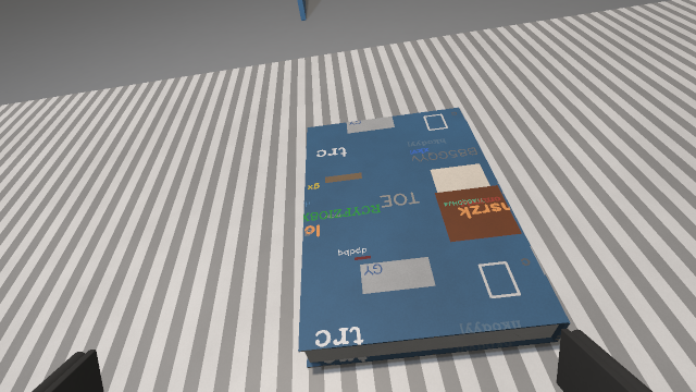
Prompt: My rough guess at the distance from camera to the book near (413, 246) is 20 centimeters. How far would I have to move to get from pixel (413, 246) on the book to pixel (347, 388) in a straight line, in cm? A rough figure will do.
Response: 7 centimeters.

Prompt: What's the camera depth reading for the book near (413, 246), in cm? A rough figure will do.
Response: 19 centimeters.

